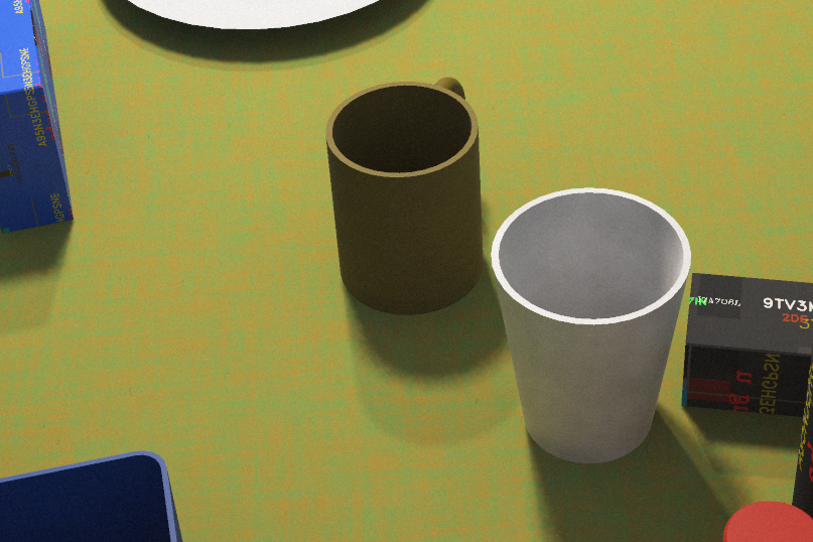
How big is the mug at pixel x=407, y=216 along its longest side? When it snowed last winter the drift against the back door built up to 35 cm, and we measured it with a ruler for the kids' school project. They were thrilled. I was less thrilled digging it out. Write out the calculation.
Depth ~ 84.1 cm
Edge pixels: (396, 82), (421, 313)
Span in the image = sqrt((421 - 396)**2 + (313 - 82)**2) = 232 px
Focal length ~ 1780 px
Real span = depth * span in the image / focal length = 84.1 * 232 / 1780 = 11.0 cm
